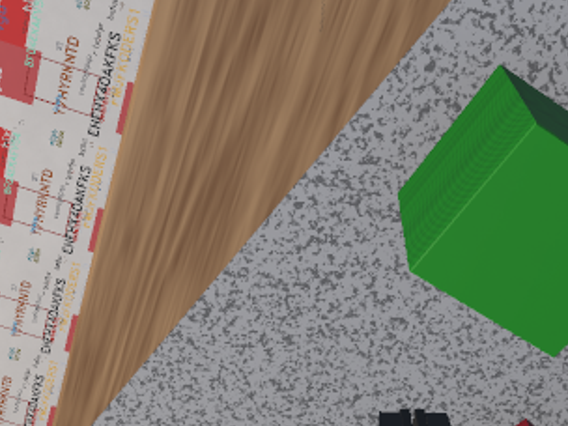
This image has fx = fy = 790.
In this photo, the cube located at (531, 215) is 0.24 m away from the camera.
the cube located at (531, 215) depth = 0.24 m
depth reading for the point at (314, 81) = 0.288 m
